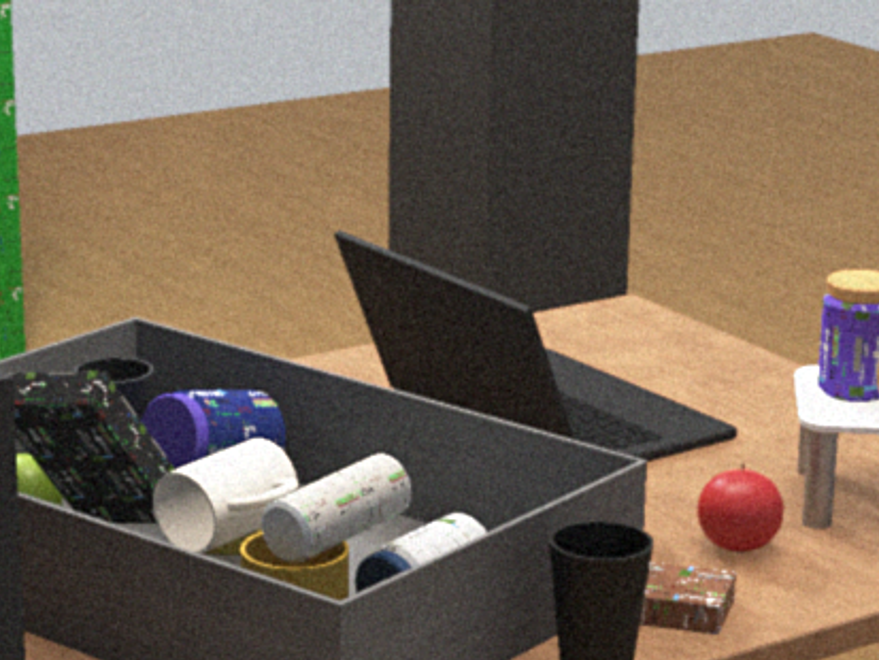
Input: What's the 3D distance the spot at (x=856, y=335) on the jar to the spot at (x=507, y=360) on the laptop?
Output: 0.33 metres.
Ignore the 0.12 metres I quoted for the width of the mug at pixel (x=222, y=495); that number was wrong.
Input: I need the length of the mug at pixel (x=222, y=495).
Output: 0.12 metres.
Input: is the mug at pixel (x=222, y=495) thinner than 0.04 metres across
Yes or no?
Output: No.
